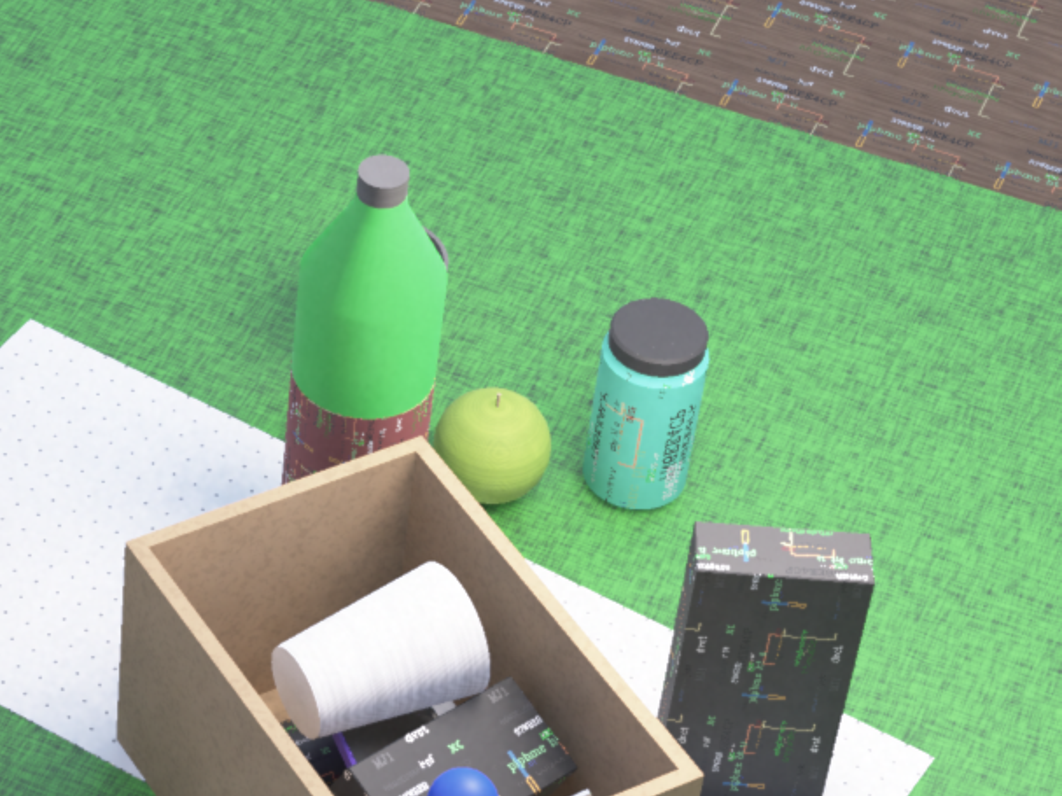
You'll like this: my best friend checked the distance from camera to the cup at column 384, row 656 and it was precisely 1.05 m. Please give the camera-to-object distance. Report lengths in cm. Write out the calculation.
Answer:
Depth ≈ 105.0 cm (from the question)
So the depth is 105.0 cm.
